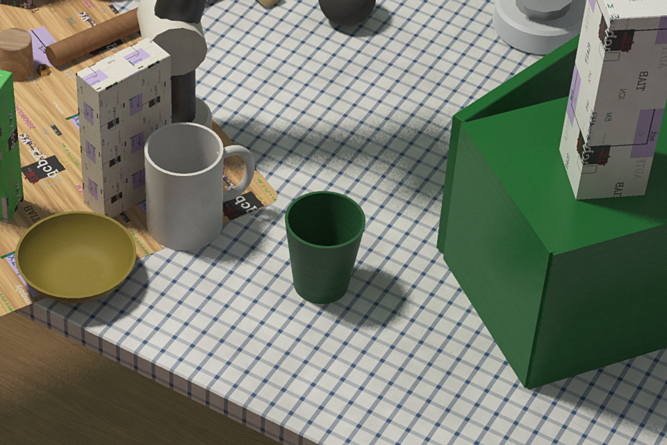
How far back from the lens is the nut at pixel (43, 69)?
roughly 2.11 m

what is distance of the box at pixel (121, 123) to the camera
roughly 1.87 m

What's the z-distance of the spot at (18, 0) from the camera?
roughly 2.17 m

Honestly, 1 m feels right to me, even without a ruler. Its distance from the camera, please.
roughly 2.17 m

